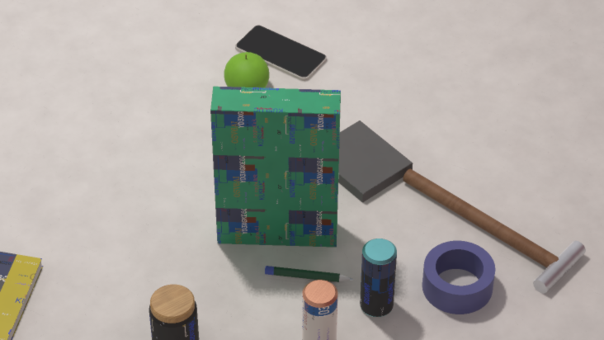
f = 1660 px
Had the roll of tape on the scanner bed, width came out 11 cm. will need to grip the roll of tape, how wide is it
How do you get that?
True span = 11.0 cm (given)
No estimate is needed, so the answer is 11.0 cm.
